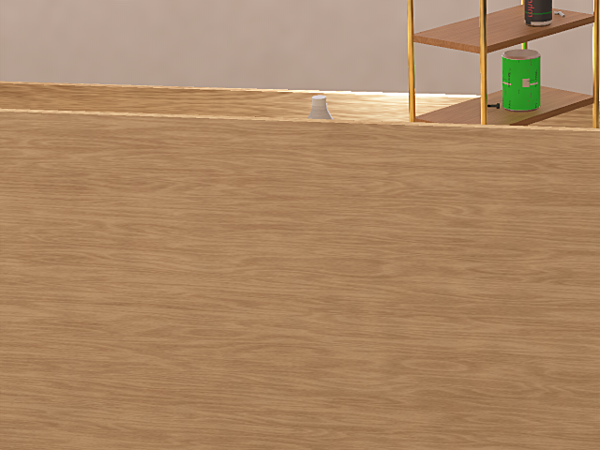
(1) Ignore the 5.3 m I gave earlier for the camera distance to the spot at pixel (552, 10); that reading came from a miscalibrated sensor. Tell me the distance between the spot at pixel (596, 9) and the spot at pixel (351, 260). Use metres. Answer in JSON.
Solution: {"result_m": 0.76}
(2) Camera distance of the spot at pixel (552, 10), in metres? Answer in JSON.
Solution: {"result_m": 4.35}
